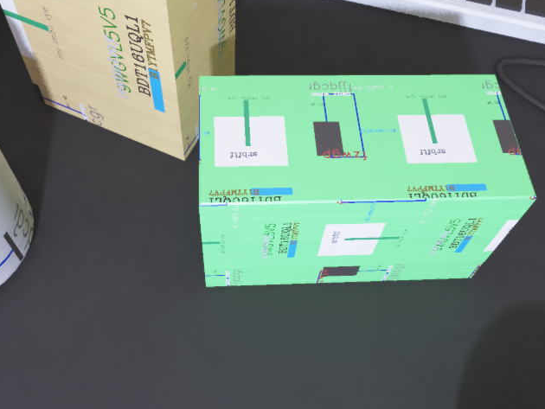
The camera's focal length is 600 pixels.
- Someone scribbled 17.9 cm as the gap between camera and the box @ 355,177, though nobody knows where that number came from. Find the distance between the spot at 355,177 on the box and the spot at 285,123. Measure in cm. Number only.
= 3.7
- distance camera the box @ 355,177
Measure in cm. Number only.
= 23.4
